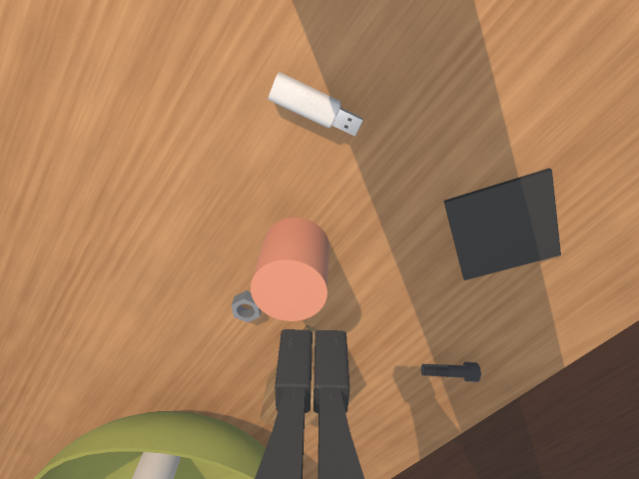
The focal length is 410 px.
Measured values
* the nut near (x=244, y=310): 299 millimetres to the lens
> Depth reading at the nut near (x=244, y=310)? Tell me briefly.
The camera is separated from the nut near (x=244, y=310) by 299 millimetres.
